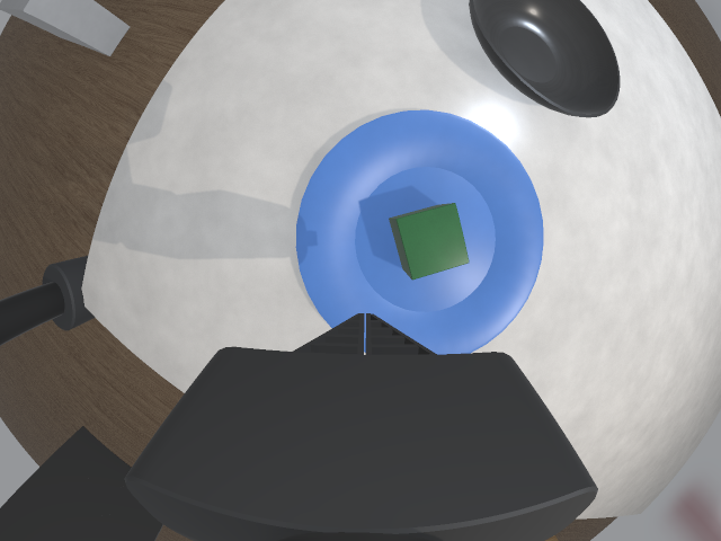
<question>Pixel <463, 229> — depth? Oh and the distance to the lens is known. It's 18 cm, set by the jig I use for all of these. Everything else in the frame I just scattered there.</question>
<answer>18 cm</answer>
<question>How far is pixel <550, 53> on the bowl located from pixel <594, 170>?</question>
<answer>10.4 cm</answer>
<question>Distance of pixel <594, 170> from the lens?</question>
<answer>17.5 cm</answer>
